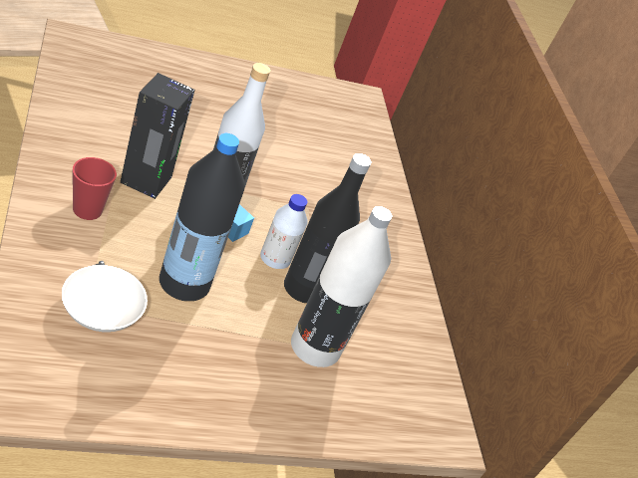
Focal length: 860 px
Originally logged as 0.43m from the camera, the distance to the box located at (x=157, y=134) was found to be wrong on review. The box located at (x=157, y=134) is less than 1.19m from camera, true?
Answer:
No
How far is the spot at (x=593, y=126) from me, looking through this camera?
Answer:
The spot at (x=593, y=126) sits about 2.25m away.
